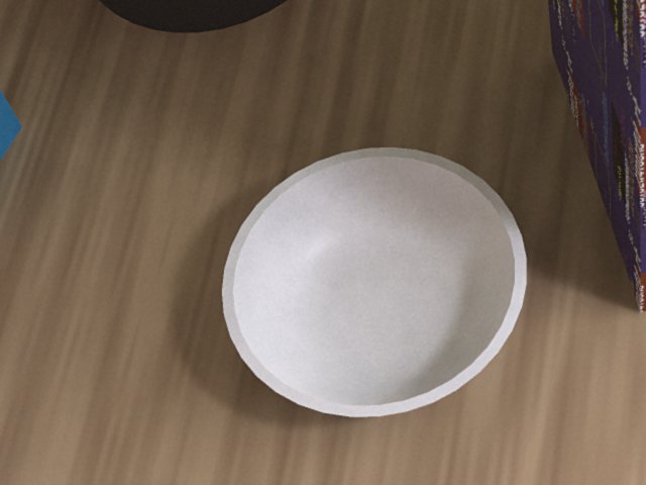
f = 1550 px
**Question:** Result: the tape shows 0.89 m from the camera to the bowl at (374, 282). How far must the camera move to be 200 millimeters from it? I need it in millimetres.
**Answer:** 690 millimeters.

